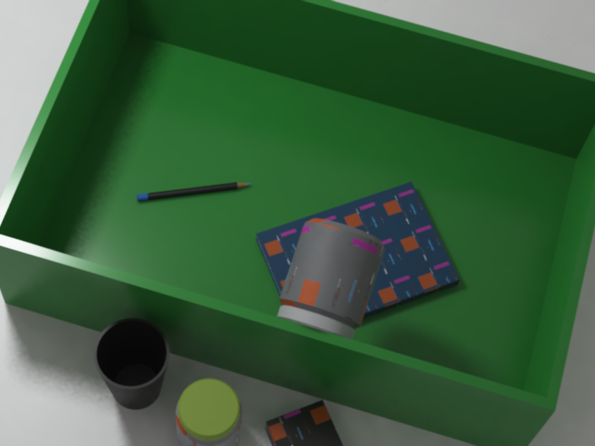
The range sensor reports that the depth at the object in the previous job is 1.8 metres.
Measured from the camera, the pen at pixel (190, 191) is 1.6 metres away.
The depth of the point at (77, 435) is 1.4 metres.
